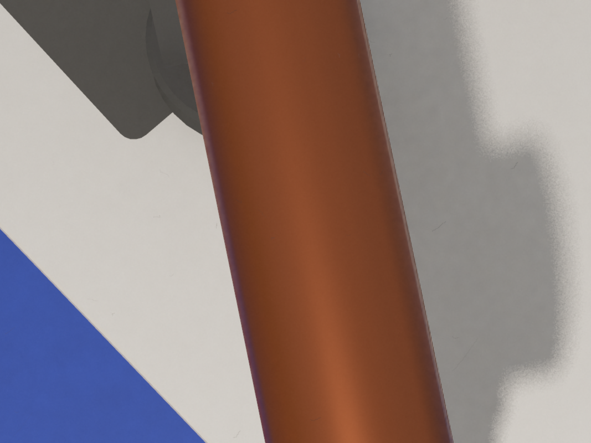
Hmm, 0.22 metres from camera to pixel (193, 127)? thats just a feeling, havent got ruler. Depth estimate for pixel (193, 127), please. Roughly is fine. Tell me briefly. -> Somewhere near 1.1 metres.
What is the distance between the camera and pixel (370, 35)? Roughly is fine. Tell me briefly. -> It's roughly 1.12 metres from the lens.
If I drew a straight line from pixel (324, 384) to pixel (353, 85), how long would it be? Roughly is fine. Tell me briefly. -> Just about 0.12 metres.
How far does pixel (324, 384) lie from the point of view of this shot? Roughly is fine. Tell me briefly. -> 0.68 metres or so.
